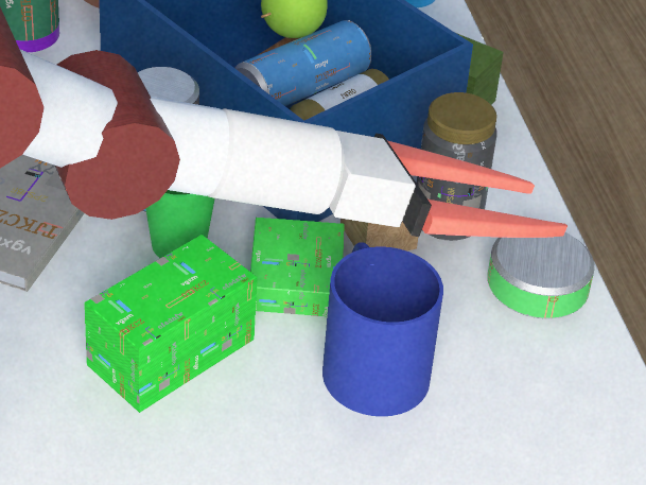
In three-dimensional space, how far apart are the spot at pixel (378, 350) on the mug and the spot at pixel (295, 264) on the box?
156 millimeters.
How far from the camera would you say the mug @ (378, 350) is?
1196 millimeters.
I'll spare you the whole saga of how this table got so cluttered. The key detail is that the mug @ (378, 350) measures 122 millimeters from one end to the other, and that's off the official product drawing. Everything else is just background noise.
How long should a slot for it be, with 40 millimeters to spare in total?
162 millimeters.
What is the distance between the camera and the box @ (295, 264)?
1259 millimeters.
